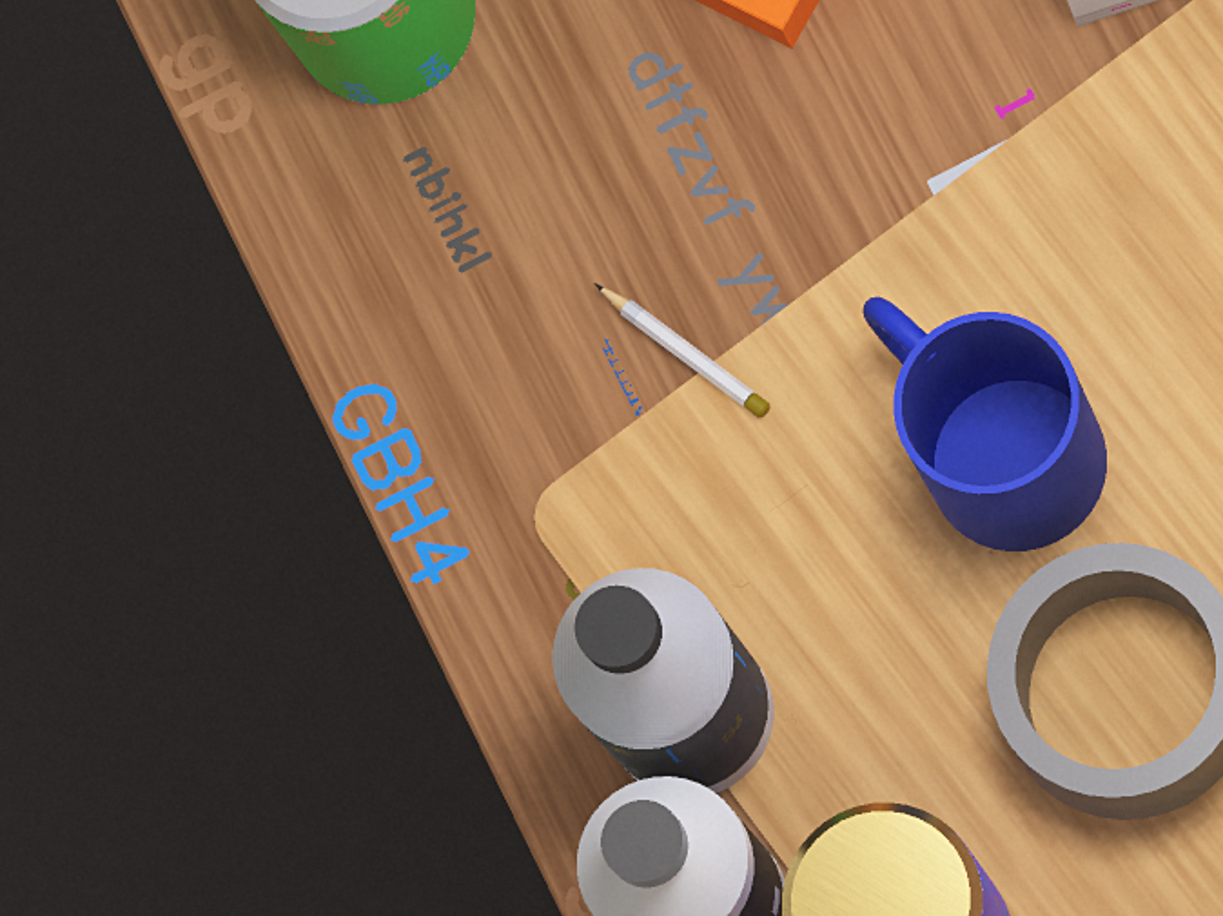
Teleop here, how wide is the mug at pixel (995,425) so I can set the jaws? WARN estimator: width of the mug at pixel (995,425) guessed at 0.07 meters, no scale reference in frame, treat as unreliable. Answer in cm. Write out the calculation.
Depth ≈ 268.5 cm
Edges: (904, 446), (1072, 370)
Apparent span = √((1072 − 904)² + (446 − 370)²) = 184 px
Focal length ≈ 7070 px
Real span = depth × apparent span / focal length = 268.5 × 184 / 7070 = 7.0 cm
